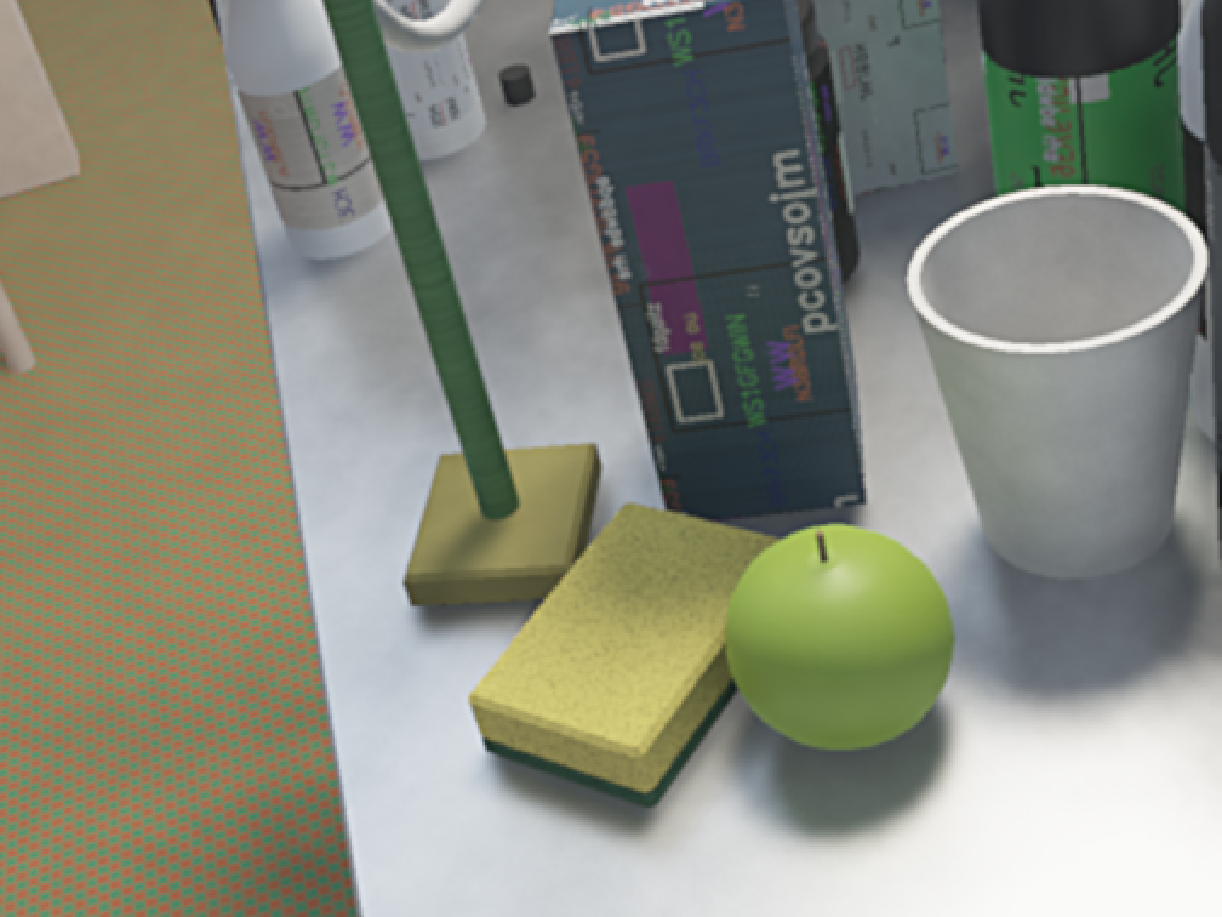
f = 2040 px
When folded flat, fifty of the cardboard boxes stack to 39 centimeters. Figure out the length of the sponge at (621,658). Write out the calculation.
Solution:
Depth ~ 63.4 cm
Opposite edges: (547, 773), (721, 525)
Size in the image = sqrt((721 - 547)**2 + (773 - 525)**2) = 303 px
True size = depth * size in the image / focal length = 63.4 * 303 / 2040 = 9.4 cm
